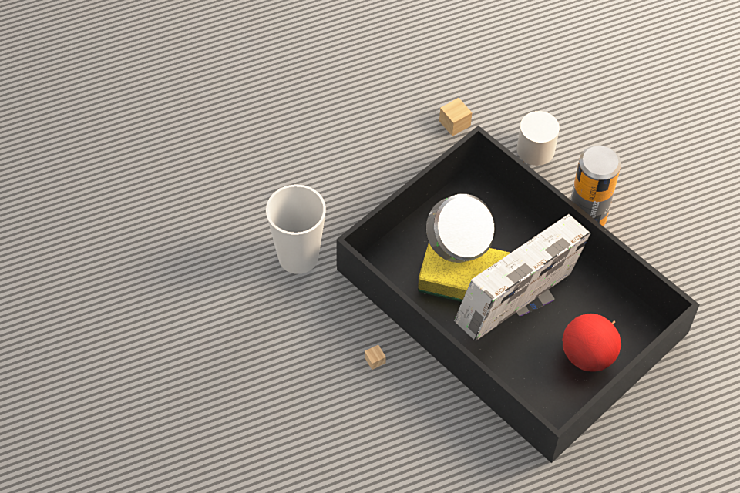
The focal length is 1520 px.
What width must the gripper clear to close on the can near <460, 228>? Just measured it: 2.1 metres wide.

Roughly 0.09 metres. The 2.1 metres figure must have the wrong number or unit.

